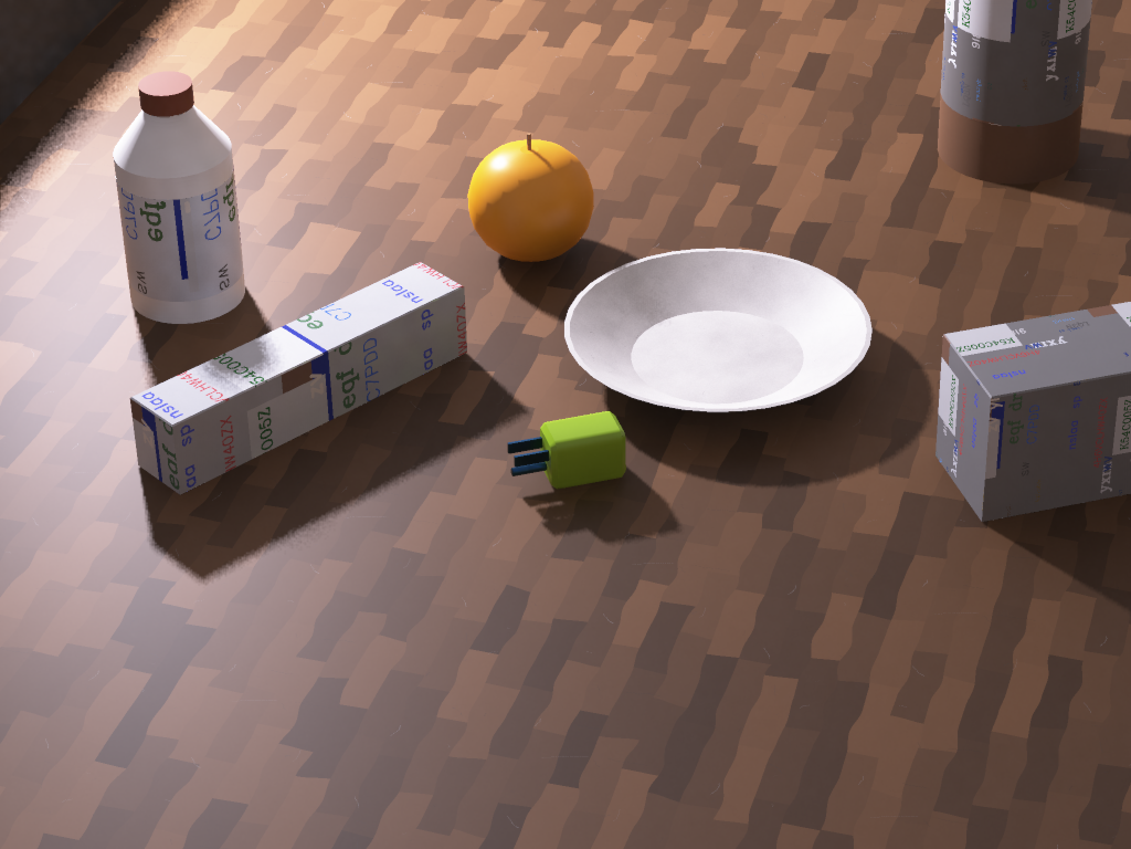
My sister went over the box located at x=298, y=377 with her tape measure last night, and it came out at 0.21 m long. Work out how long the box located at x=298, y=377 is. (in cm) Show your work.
True size ≈ 21.0 cm (from the question)
Answer: 21.0 cm
